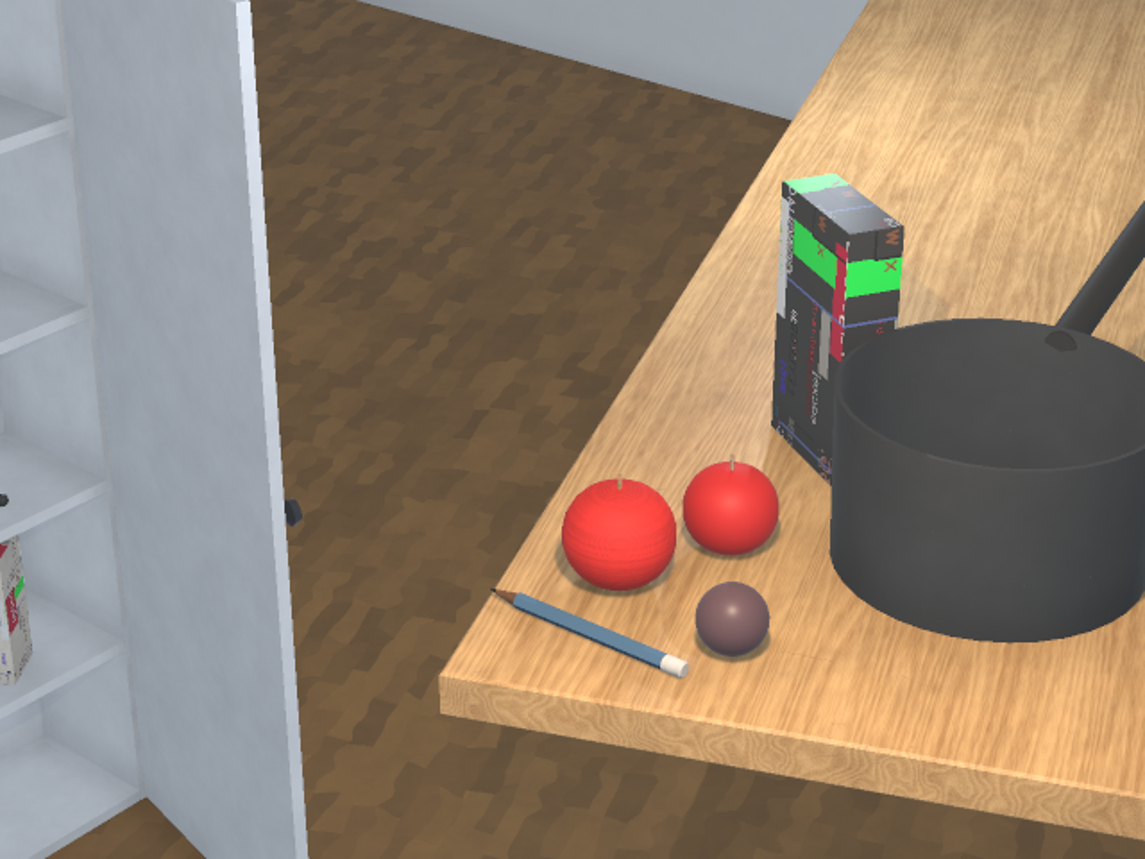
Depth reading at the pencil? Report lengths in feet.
4.4 feet
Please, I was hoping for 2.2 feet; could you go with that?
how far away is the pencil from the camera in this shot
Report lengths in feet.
4.4 feet
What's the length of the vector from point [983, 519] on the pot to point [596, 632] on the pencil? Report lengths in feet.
0.8 feet
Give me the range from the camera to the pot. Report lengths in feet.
4.3 feet
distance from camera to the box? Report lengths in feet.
4.8 feet
